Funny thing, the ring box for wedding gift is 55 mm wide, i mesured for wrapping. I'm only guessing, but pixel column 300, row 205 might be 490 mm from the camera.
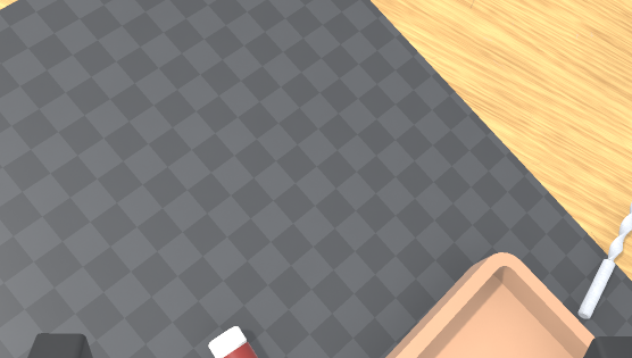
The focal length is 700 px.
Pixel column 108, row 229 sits 348 mm from the camera.
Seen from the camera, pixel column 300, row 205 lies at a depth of 378 mm.
